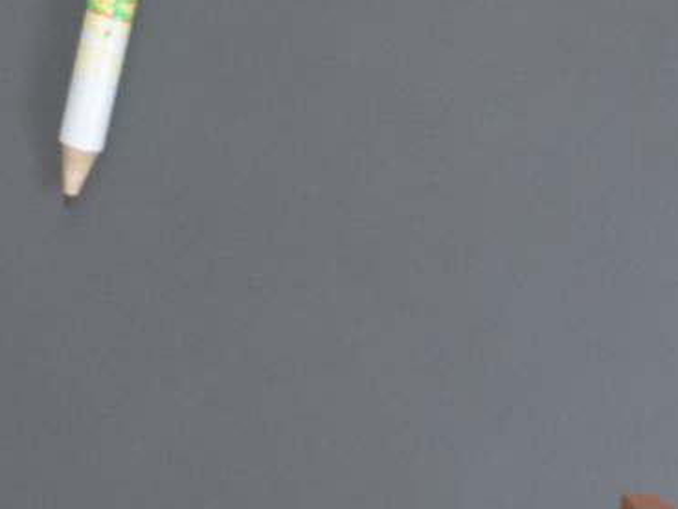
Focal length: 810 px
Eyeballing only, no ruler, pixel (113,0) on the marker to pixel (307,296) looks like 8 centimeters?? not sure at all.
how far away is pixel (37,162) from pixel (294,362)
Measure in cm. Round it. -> 9 centimeters.
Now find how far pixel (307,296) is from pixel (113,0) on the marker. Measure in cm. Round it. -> 9 centimeters.
